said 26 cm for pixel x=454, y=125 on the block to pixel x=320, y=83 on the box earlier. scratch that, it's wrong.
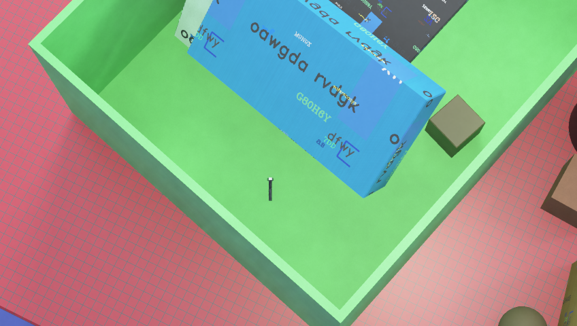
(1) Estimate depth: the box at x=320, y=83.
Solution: 81.7 cm
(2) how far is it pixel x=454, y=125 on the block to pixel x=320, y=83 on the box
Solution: 17.4 cm
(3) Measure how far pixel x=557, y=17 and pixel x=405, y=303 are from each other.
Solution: 28.7 cm
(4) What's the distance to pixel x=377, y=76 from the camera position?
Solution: 79.2 cm
